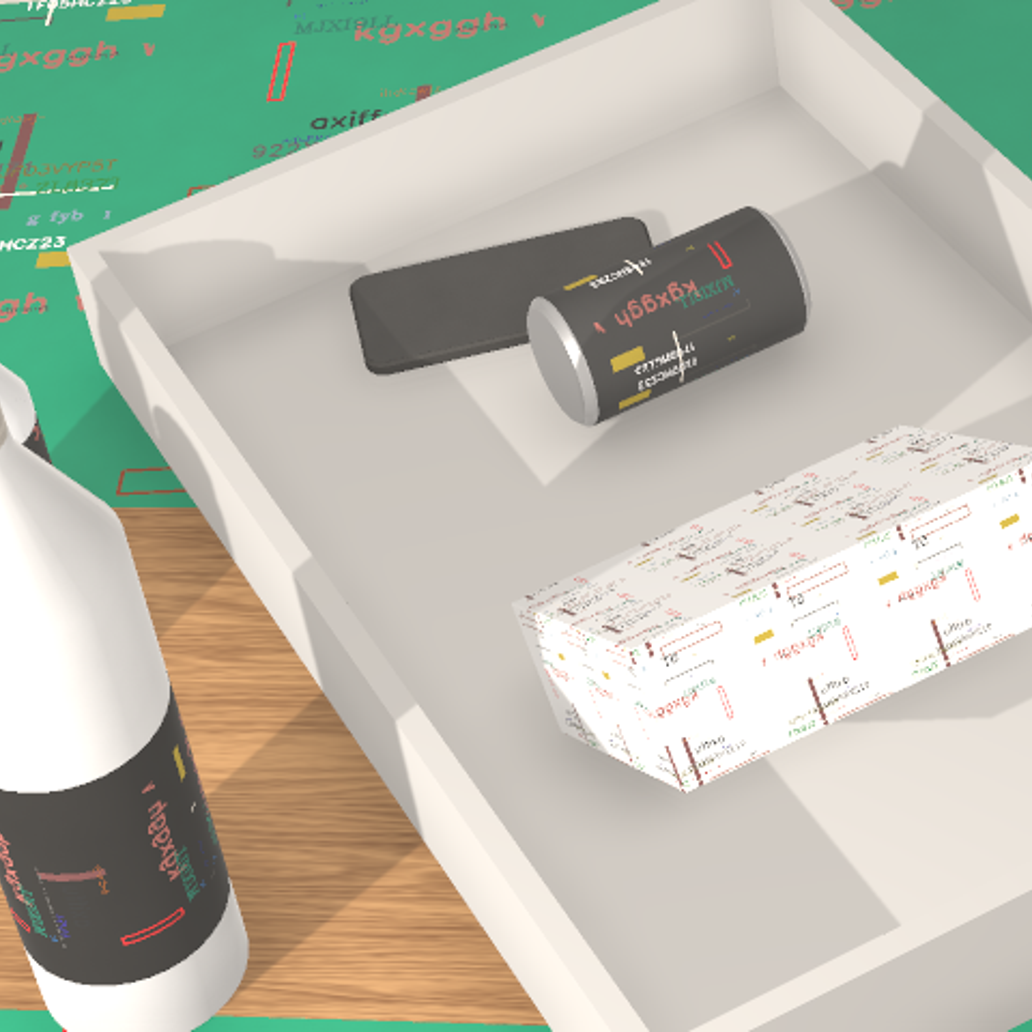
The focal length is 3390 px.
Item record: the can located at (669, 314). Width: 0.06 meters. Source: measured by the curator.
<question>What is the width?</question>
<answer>0.06 meters</answer>
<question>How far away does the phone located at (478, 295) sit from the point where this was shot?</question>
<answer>1.56 meters</answer>
